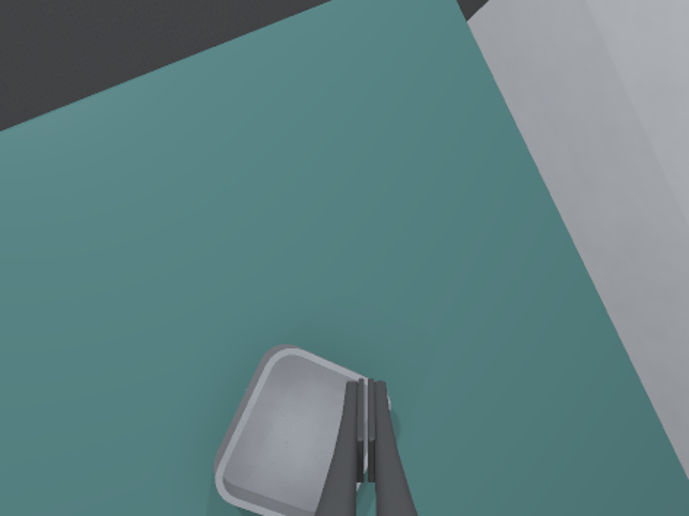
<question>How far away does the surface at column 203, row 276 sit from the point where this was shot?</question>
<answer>about 40.5 centimeters</answer>
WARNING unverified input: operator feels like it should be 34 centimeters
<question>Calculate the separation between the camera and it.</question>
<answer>about 40.5 centimeters</answer>
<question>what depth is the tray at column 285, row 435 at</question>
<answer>about 41.1 centimeters</answer>
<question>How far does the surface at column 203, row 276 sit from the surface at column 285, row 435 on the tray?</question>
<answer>about 12.9 centimeters</answer>
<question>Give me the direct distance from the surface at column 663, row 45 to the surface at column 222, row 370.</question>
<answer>about 54 centimeters</answer>
